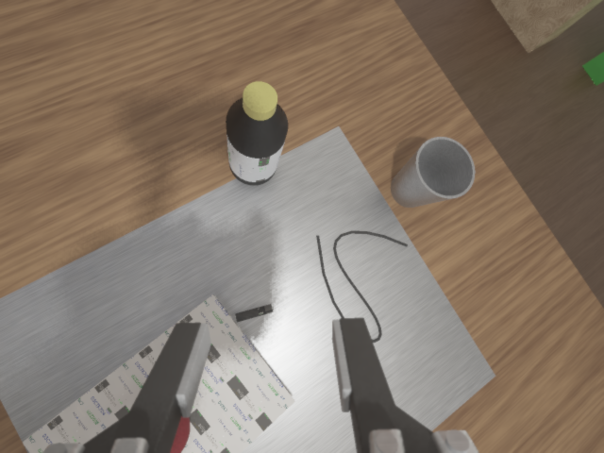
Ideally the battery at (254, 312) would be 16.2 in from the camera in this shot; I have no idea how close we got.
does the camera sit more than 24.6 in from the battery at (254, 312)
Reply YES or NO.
NO
